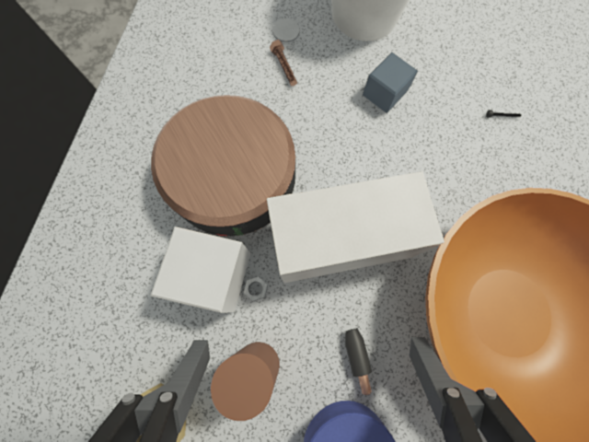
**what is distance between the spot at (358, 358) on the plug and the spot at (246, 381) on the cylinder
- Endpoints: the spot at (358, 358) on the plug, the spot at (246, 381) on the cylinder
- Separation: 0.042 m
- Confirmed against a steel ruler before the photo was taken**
0.042 m

